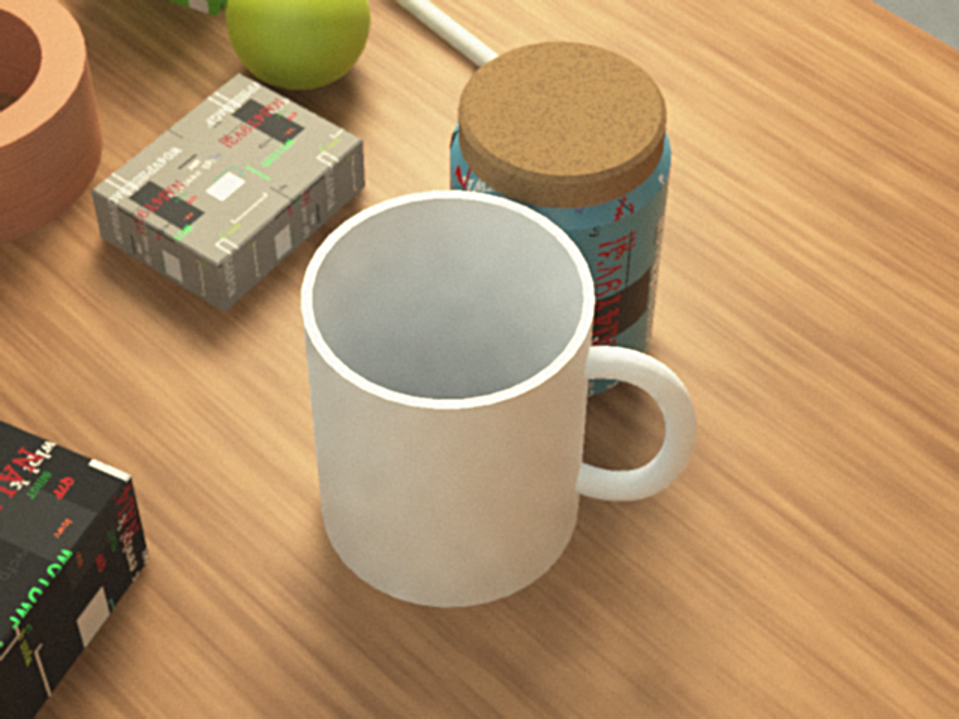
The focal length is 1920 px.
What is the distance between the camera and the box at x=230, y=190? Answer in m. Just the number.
0.73
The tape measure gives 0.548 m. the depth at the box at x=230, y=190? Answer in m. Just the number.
0.548
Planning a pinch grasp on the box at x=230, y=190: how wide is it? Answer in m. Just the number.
0.066
